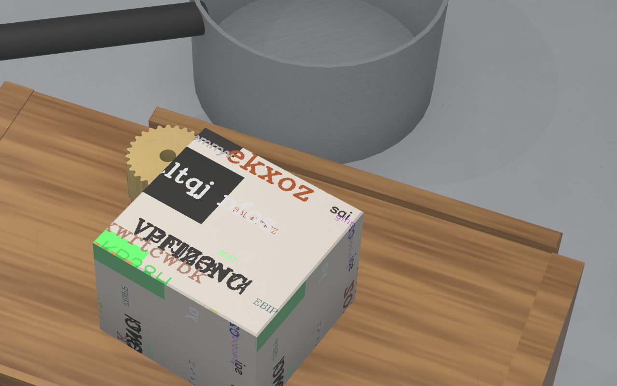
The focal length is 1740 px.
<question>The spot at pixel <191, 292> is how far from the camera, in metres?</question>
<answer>0.702 m.</answer>
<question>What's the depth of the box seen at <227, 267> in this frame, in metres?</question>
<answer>0.711 m.</answer>
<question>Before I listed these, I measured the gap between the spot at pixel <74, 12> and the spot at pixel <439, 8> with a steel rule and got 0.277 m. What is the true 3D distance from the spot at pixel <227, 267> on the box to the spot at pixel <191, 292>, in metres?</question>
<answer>0.021 m.</answer>
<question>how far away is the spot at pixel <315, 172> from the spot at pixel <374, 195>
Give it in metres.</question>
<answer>0.039 m.</answer>
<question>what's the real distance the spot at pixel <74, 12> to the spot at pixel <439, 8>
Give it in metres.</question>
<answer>0.277 m.</answer>
